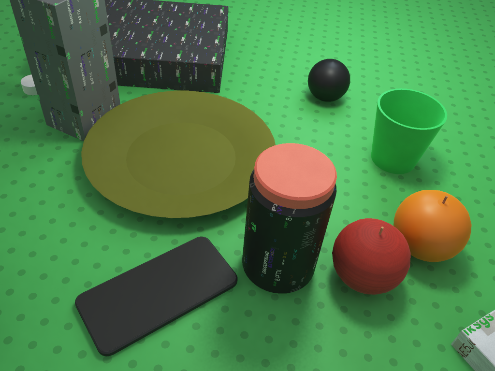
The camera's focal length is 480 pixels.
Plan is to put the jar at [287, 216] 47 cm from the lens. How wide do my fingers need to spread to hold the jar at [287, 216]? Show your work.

Distance from the camera ≈ 45.5 cm
Endpoints: (247, 207), (325, 229)
Span in pixels = sqrt((325 - 247)^2 + (229 - 207)^2) = 81 px
Actual span = distance from the camera * span in pixels / focal length = 45.5 * 81 / 480 = 7.7 cm
